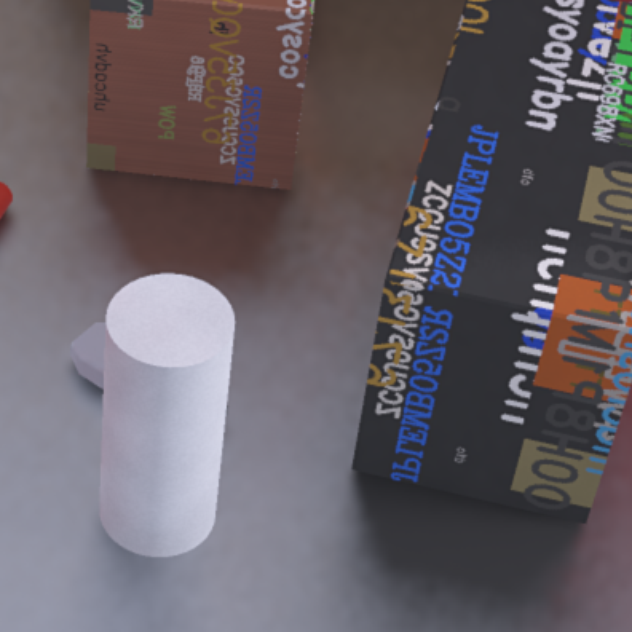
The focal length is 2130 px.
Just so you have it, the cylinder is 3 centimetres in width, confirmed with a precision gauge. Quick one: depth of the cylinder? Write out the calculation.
Real size ≈ 3.0 cm (your figure)
Endpoints: (102, 413), (223, 417)
Size in pixels = √((223 − 102)² + (417 − 413)²) = 121 px
Depth = focal length × real size ÷ size in pixels = 2130 × 3.0 ÷ 121 = 52.8 cm
